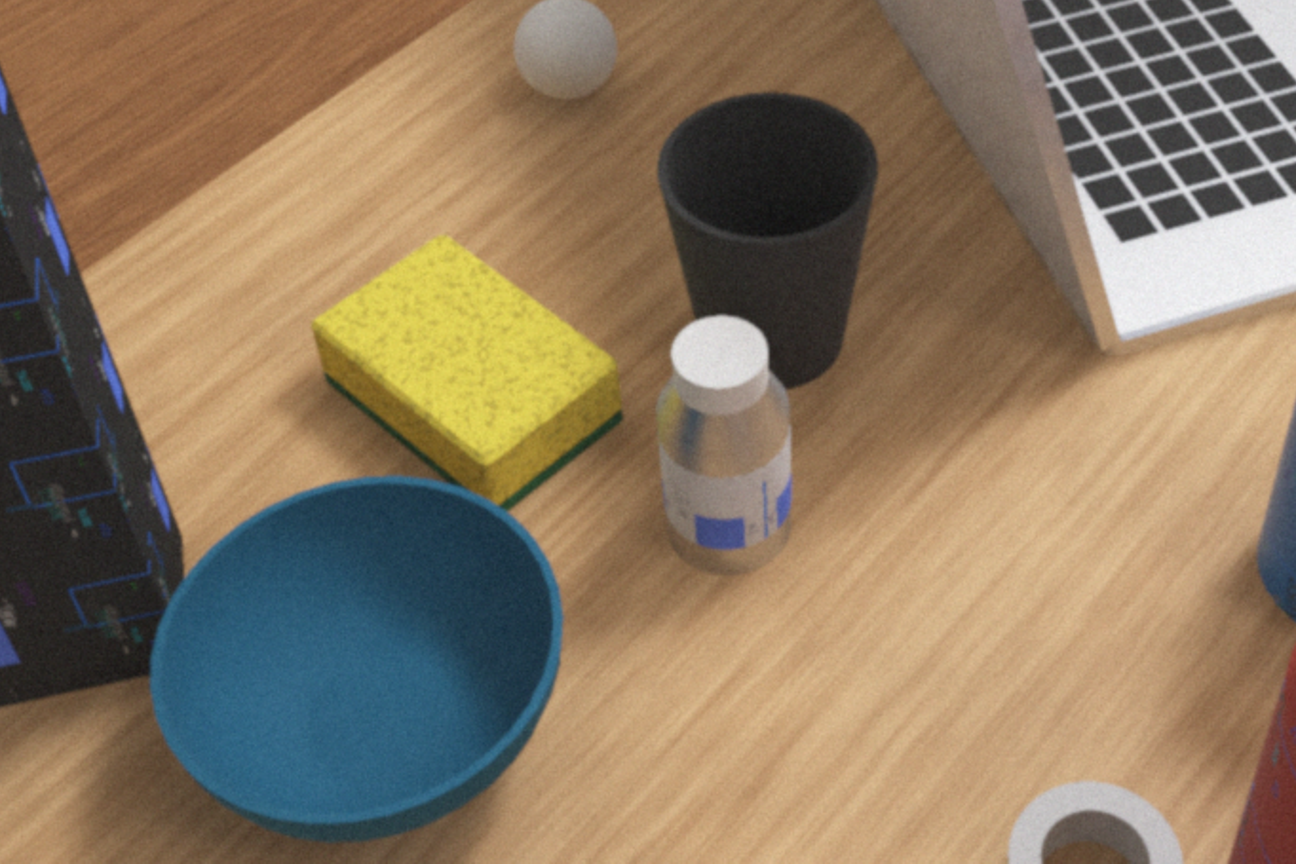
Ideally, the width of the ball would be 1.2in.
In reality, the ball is 1.6in wide.
